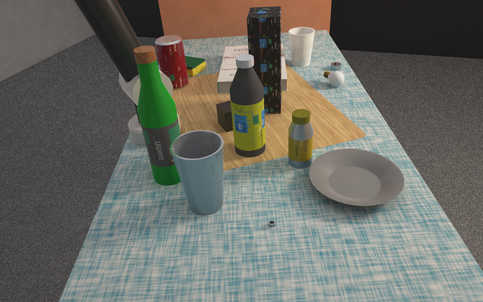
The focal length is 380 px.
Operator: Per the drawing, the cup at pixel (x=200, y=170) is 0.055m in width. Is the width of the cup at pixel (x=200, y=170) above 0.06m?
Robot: No
